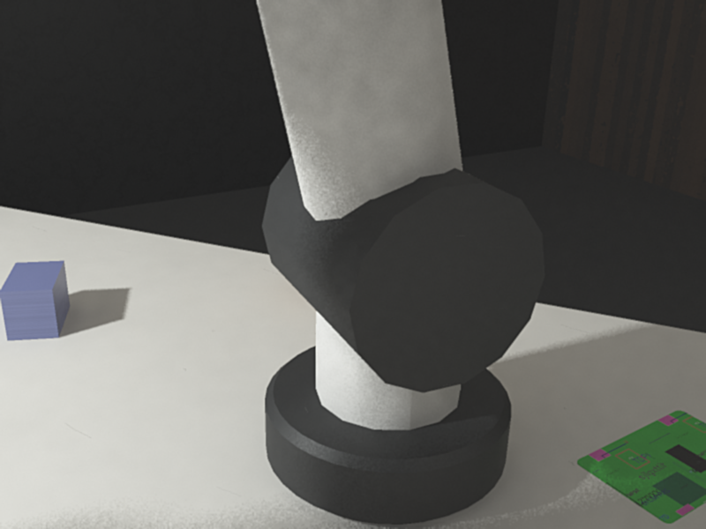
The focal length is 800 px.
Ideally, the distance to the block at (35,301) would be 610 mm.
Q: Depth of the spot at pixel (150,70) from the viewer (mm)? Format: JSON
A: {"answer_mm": 2912}
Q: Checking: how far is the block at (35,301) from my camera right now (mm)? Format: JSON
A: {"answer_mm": 488}
